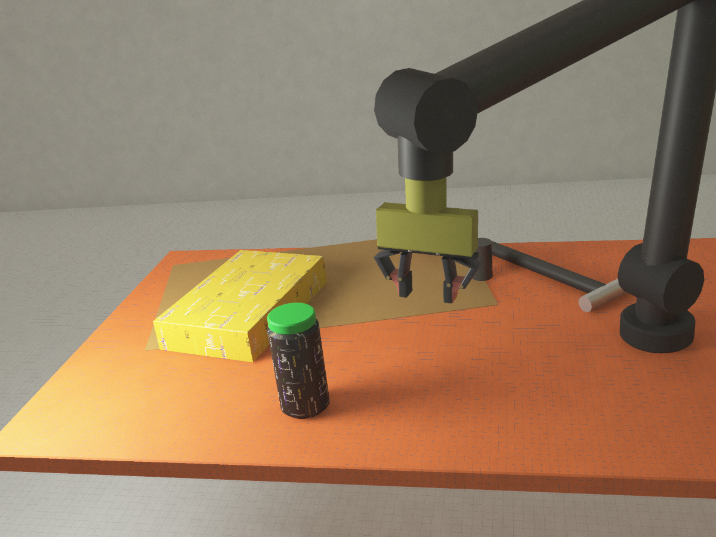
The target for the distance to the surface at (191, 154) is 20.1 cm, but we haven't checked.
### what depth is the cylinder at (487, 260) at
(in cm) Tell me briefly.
I'd estimate 135.3 cm.

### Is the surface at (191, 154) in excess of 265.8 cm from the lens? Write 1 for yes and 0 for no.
1

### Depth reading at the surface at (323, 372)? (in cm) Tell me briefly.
About 104.1 cm.

